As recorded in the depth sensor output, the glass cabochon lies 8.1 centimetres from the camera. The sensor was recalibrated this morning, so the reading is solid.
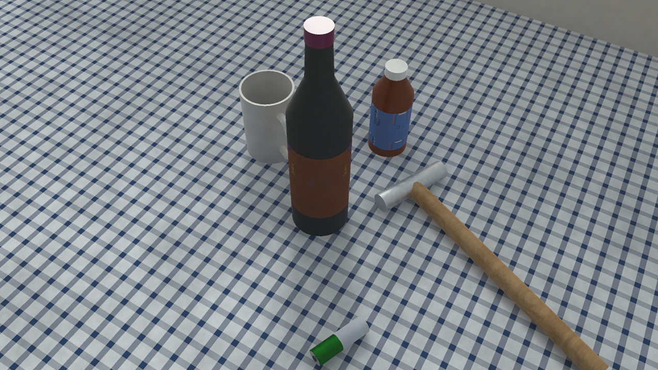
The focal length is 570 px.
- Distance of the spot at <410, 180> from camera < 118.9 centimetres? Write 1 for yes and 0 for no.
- 1
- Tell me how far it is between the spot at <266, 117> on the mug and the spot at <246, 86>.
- 6.3 centimetres
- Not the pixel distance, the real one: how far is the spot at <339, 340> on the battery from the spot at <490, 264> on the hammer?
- 21.2 centimetres
